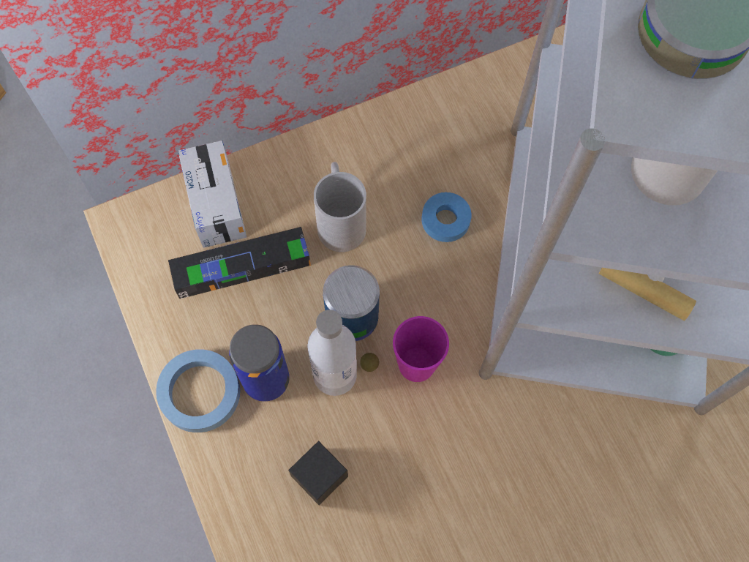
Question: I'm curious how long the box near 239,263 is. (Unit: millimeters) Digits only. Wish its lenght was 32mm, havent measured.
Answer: 190

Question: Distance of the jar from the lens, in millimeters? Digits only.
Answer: 1145

